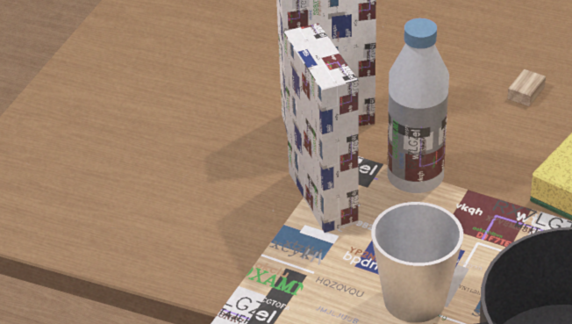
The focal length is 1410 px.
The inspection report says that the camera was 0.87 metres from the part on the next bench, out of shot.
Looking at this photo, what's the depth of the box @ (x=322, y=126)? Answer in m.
1.27
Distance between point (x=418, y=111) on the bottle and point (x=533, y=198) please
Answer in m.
0.15
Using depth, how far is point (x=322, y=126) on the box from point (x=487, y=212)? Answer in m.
0.21
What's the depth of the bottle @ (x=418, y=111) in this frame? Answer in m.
1.32
